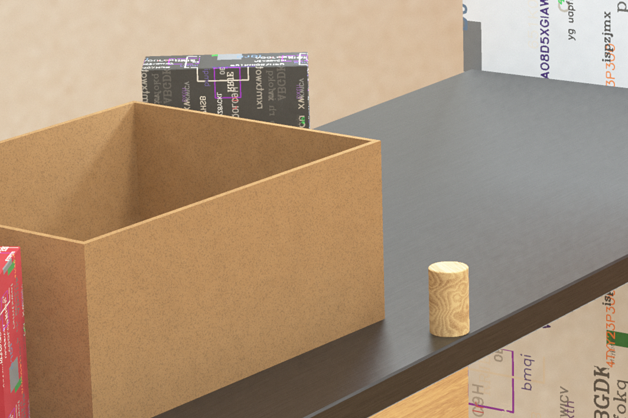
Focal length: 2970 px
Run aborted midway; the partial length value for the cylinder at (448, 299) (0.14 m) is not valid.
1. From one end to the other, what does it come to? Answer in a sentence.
The span of the cylinder at (448, 299) along its longest direction is 0.07 m.
